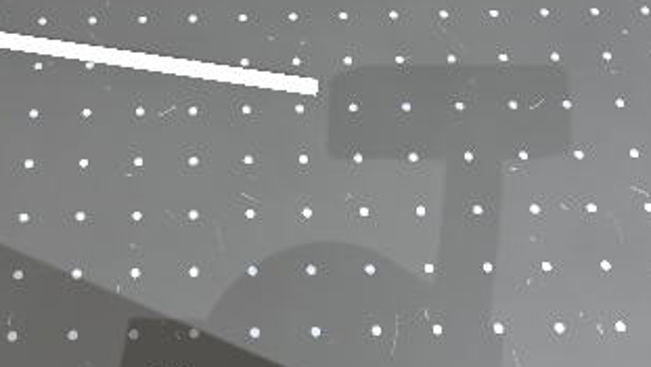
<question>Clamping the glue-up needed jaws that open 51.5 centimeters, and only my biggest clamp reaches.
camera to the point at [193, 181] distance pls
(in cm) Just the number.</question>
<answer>20.7</answer>
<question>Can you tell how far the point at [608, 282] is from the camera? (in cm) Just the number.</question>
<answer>22.7</answer>
